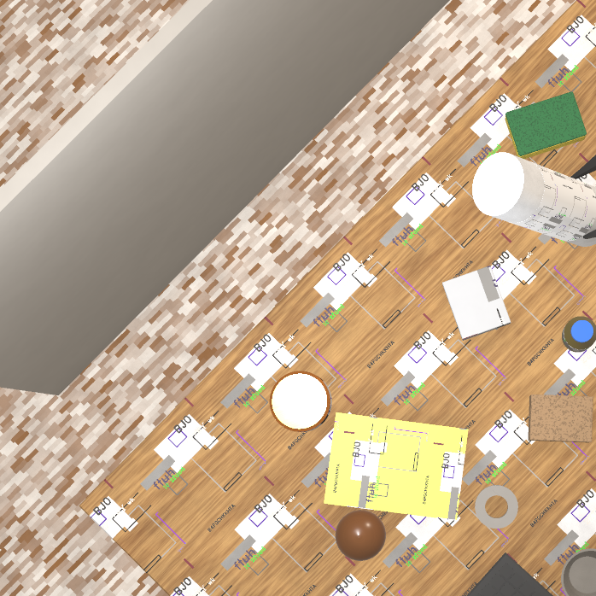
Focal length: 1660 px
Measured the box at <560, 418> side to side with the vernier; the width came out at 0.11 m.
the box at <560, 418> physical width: 0.11 m
